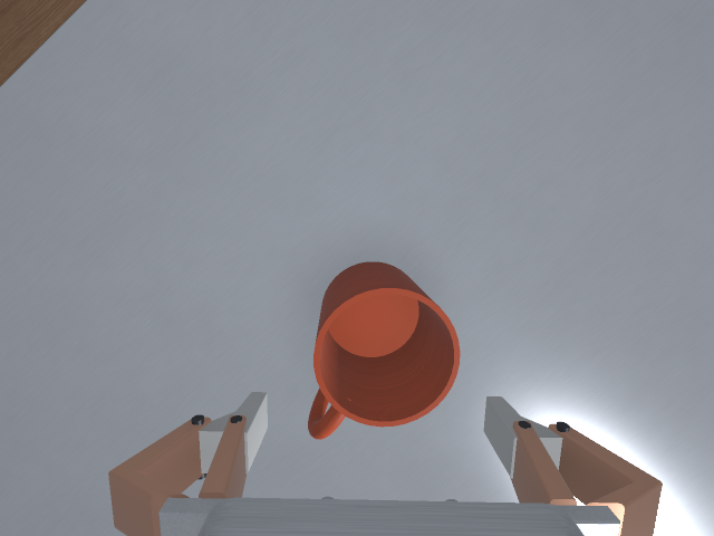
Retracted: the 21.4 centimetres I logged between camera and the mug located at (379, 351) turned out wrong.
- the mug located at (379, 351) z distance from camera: 25.7 centimetres.
